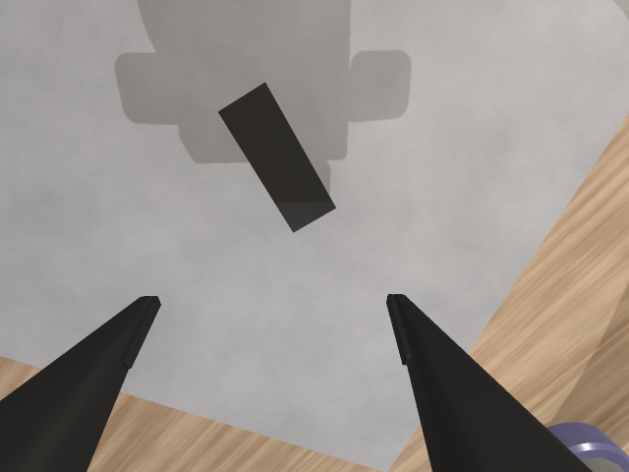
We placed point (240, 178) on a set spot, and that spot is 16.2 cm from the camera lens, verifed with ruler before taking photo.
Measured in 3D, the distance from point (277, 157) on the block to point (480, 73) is 11 cm.
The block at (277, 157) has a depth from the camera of 13.4 cm.
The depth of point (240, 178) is 16.2 cm.
